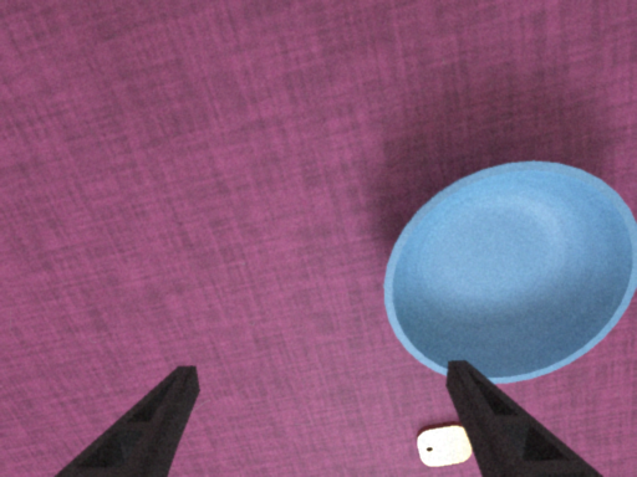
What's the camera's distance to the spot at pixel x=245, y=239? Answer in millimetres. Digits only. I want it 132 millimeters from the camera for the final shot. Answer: 166
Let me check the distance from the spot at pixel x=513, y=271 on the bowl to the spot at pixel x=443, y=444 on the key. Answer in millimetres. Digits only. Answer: 99
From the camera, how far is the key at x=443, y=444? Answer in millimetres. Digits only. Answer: 202
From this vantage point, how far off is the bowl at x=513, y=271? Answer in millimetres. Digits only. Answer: 164
